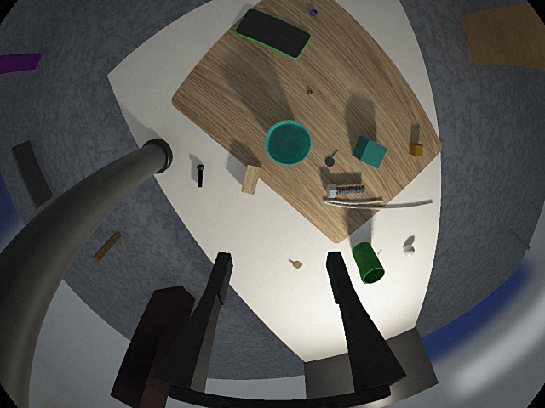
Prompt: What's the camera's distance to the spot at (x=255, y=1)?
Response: It's about 11.2 inches away.

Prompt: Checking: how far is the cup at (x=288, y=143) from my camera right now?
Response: Roughly 17.3 inches from the viewpoint.

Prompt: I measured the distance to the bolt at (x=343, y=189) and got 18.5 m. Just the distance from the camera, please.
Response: I think there's been a mix-up: it looks like 18.5 inches, not 18.5 m.

